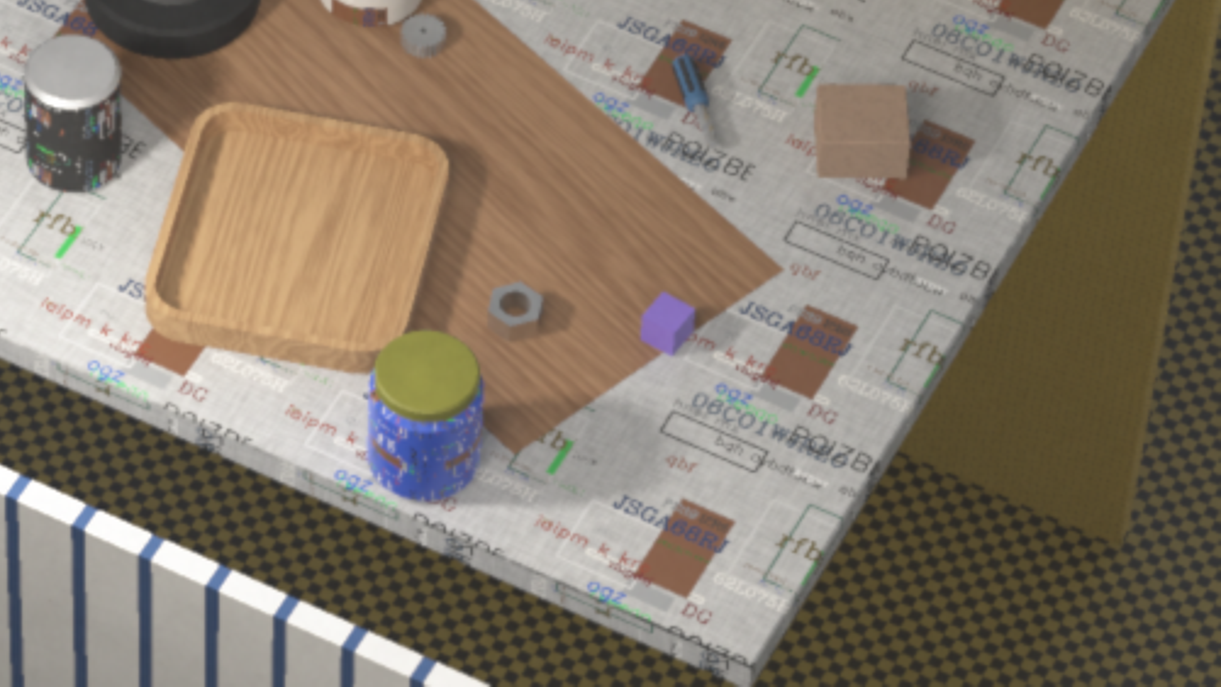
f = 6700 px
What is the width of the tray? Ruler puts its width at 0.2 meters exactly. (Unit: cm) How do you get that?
Physical span = 20.0 cm (your figure)
Answer: 20.0 cm
